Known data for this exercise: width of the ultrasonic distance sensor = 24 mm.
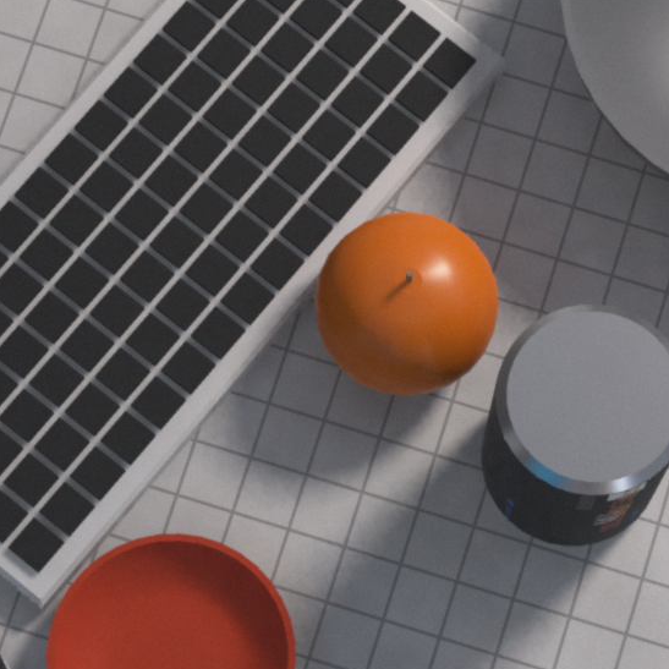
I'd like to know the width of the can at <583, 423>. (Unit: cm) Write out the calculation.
Depth ≈ 106.2 cm
Endpoints: (497, 382), (667, 467)
Size in pixels = sqrt((667 - 497)^2 + (467 - 382)^2) = 190 px
Focal length ≈ 2840 px
Physical size = depth * size in pixels / focal length = 106.2 * 190 / 2840 = 7.1 cm
